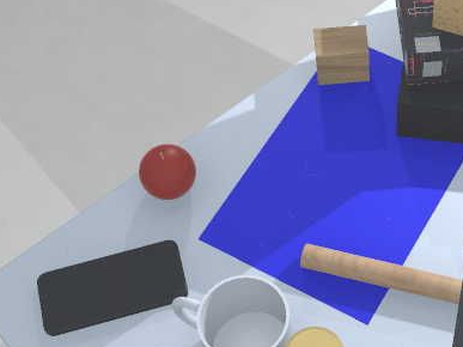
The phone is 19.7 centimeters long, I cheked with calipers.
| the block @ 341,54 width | 7.9 centimeters |
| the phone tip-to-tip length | 19.7 centimeters |
